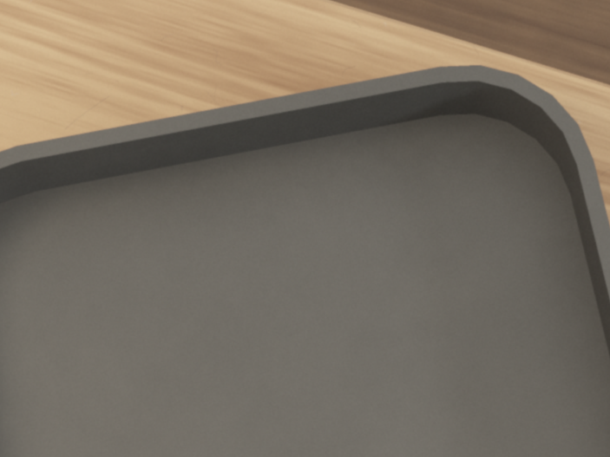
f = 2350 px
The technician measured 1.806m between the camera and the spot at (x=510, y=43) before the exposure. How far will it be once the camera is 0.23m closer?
1.576m
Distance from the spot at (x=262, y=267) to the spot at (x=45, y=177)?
0.08m
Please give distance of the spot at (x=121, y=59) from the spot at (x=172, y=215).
0.063m
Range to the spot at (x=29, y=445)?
0.784m
